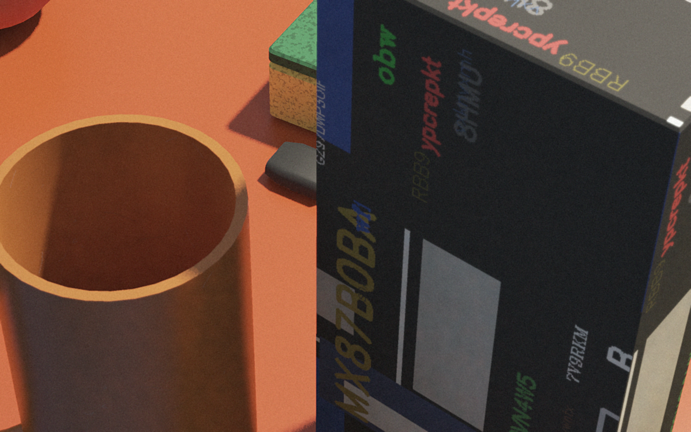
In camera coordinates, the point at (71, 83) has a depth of 60.8 cm.
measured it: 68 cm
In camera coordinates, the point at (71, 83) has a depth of 68 cm.
